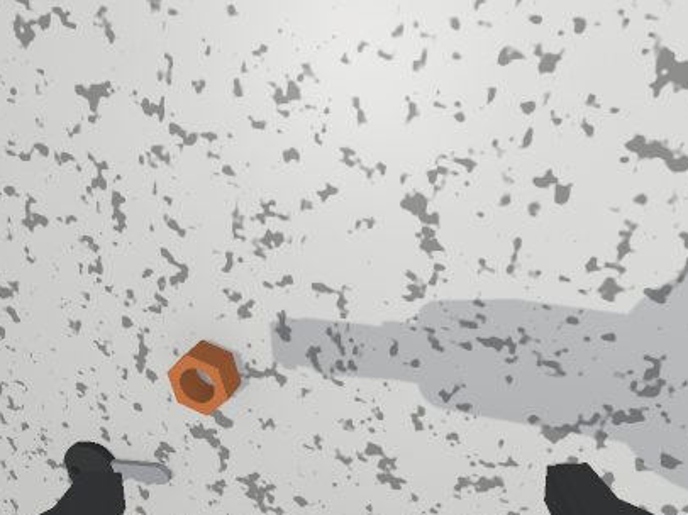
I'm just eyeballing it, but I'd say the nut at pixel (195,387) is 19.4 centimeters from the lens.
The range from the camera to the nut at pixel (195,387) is 22.2 centimeters.
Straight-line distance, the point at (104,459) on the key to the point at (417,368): 12.9 centimeters.
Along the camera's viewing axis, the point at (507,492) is 20.5 centimeters out.
